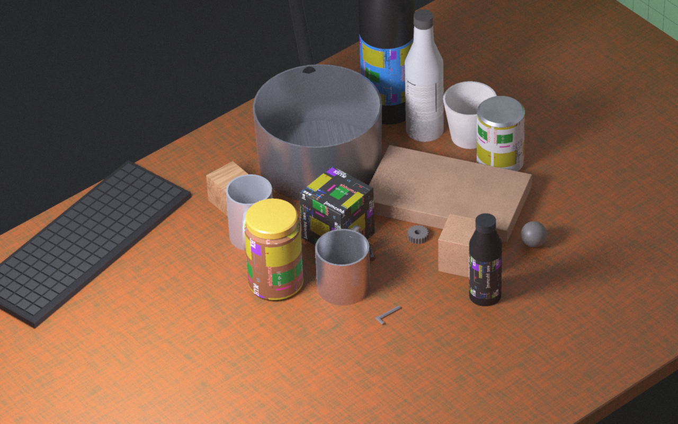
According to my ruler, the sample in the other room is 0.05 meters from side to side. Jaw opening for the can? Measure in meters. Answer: Measured across, the can comes to 0.07 meters.
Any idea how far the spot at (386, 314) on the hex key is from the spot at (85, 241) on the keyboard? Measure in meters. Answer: The segment joining the spot at (386, 314) on the hex key and the spot at (85, 241) on the keyboard has a length of 0.48 meters.
